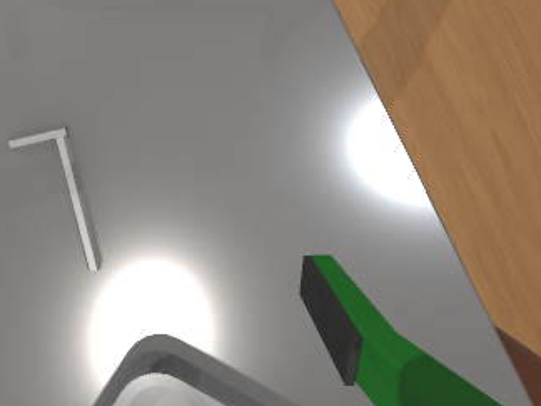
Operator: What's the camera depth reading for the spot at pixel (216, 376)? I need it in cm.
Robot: 22.9 cm
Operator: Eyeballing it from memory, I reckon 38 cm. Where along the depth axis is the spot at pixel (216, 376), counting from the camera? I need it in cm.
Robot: 22.9 cm
